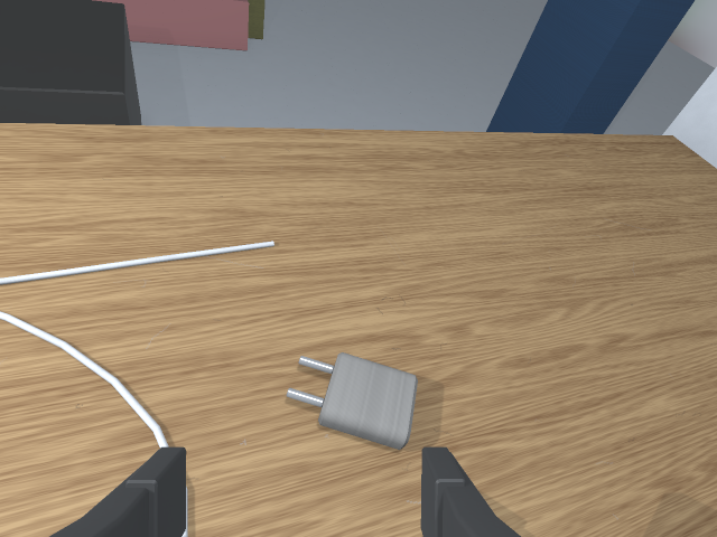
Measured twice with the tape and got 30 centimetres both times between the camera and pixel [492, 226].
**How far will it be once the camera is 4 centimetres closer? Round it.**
26 centimetres

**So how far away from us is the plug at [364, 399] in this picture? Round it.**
18 centimetres

